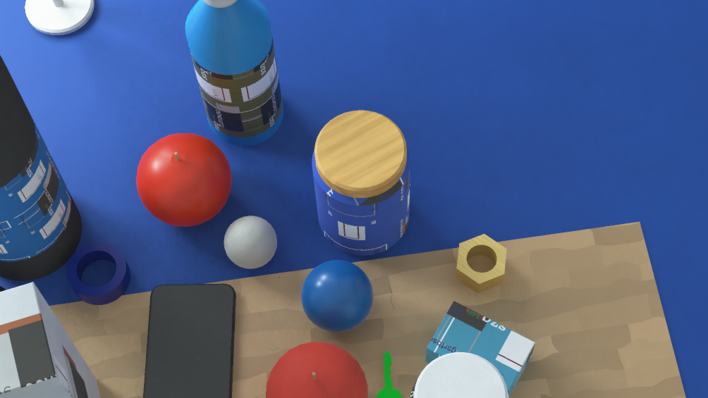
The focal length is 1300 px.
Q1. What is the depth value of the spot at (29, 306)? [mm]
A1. 842

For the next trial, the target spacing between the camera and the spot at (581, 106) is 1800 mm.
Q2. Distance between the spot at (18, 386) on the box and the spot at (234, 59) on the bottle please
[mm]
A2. 309

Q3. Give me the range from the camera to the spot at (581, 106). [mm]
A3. 1126

